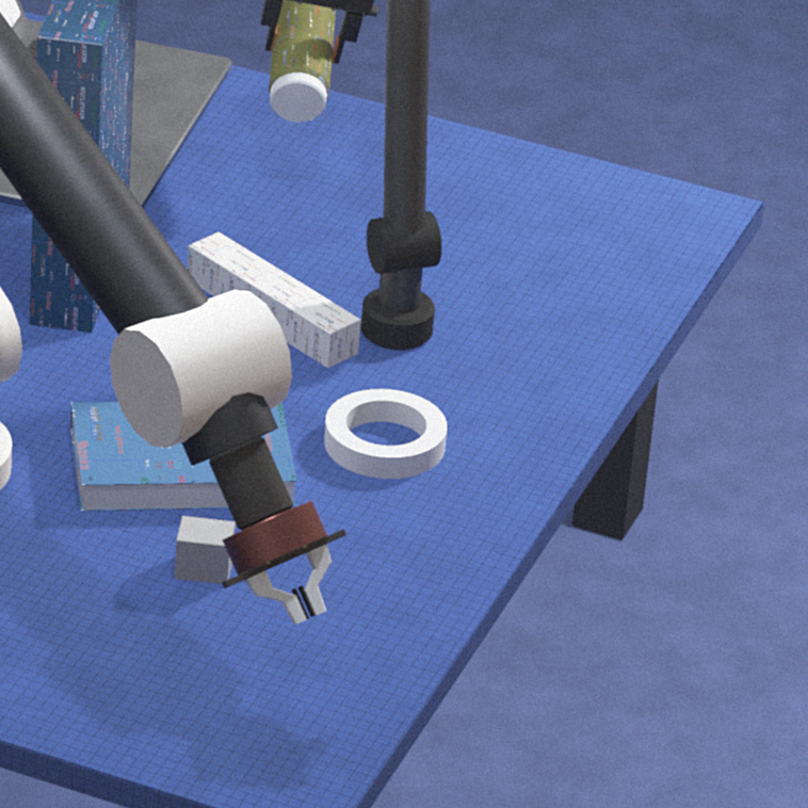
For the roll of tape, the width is 0.11 m.
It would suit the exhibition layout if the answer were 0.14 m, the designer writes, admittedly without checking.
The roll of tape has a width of 0.11 m.
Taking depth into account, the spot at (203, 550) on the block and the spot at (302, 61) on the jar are 0.68 m apart.
